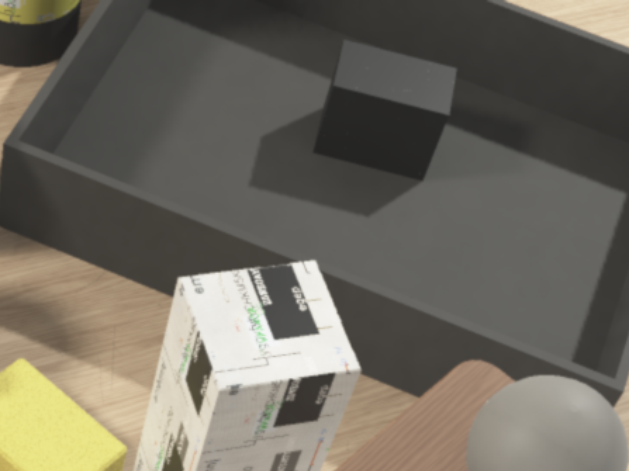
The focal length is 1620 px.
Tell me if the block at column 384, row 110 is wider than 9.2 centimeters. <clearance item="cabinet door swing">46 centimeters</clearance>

No.

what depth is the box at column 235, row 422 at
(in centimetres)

77

